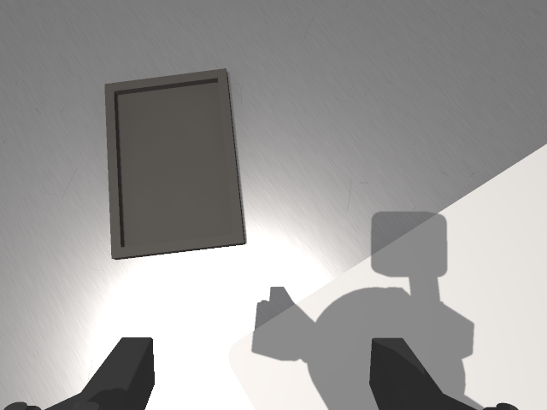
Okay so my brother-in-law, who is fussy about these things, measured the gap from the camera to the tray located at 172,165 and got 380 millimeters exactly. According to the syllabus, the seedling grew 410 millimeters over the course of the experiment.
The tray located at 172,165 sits 380 millimeters from the camera.
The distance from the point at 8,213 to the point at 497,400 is 391 millimeters.
